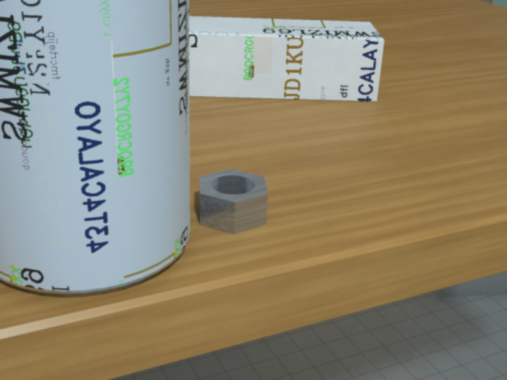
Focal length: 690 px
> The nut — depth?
10 in
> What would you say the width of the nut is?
1 in
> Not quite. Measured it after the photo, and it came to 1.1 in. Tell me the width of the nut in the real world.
1.1 in
